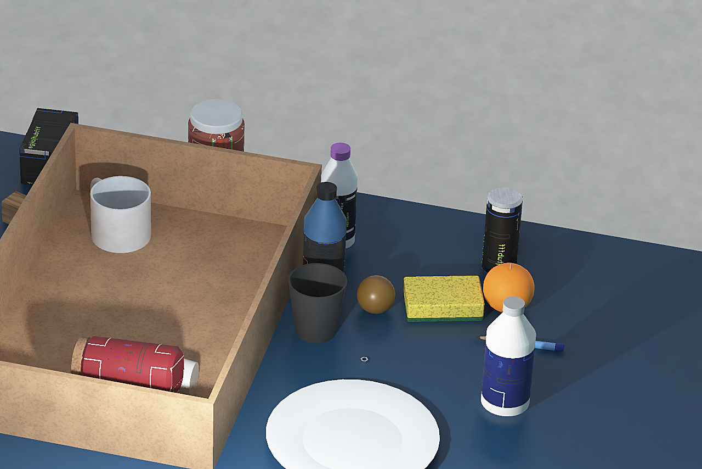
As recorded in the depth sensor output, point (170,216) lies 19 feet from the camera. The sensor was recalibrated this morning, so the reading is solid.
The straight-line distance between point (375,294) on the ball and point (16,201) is 3 feet.
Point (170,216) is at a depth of 19 feet.
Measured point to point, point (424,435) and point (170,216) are 3 feet apart.
